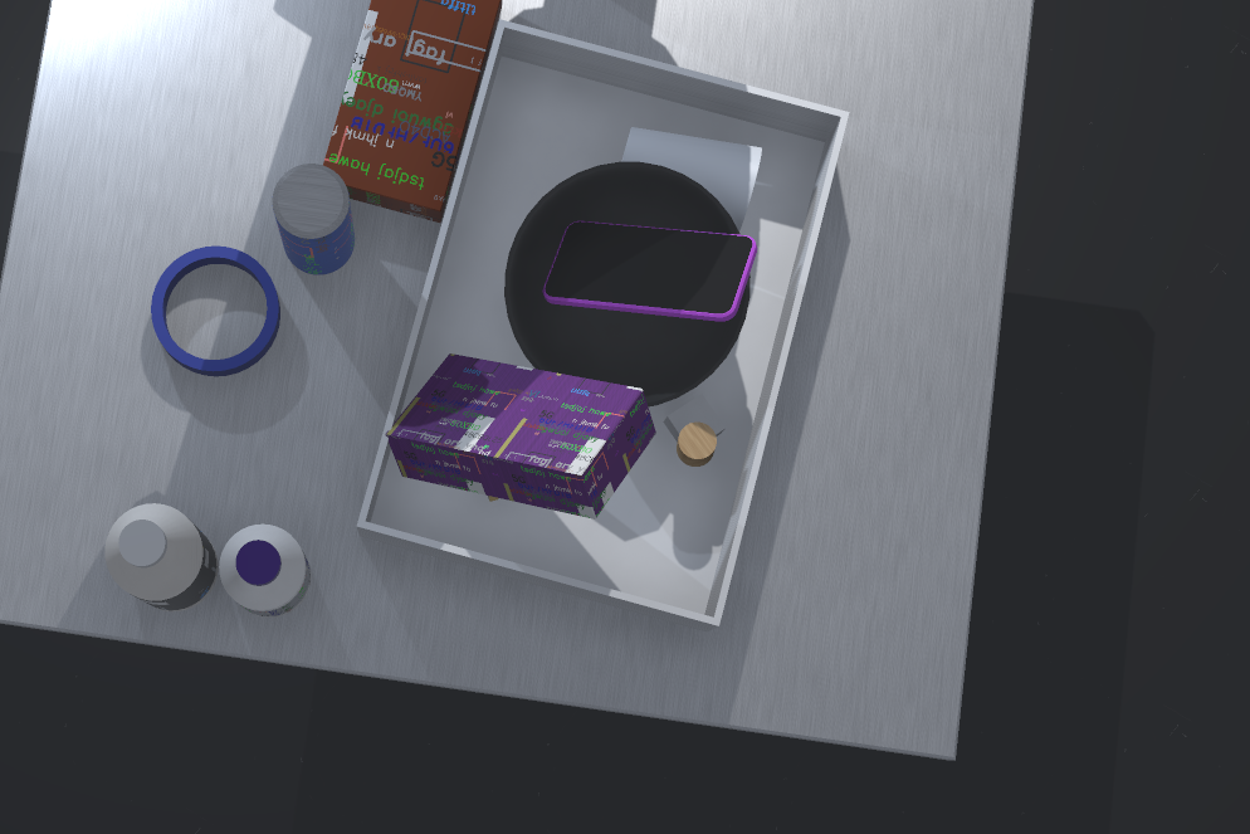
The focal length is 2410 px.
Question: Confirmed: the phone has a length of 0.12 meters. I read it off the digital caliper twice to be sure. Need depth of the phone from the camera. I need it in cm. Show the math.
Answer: Physical size ≈ 12.0 cm (from the question)
Endpoints: (555, 259), (748, 280)
Size in pixels = √((748 − 555)² + (280 − 259)²) = 194 px
Distance from the camera = focal length × physical size / size in pixels = 2410 × 12.0 / 194 = 149.1 cm
